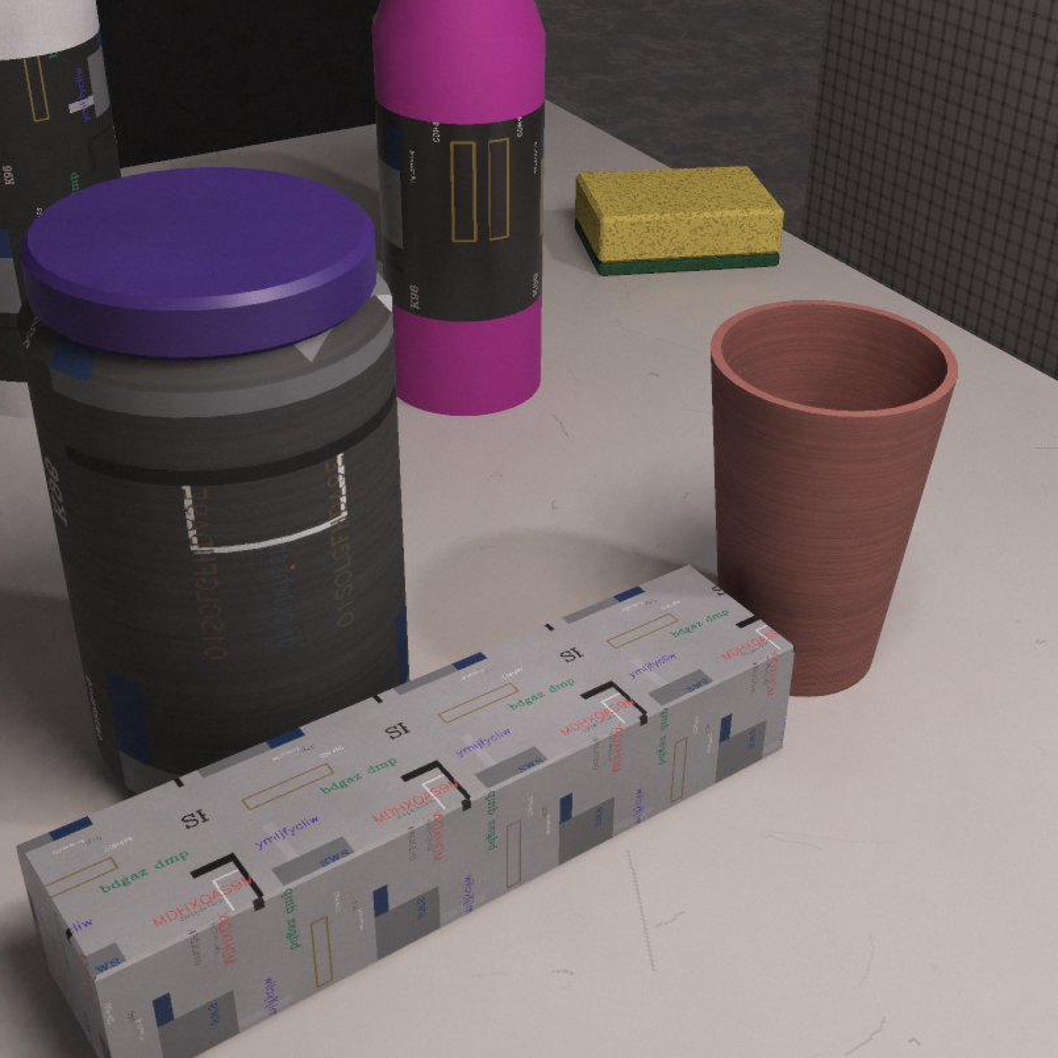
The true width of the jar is 8 centimeters.
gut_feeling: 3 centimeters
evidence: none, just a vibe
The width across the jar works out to 8 centimeters.
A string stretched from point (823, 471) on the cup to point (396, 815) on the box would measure 14 centimeters.
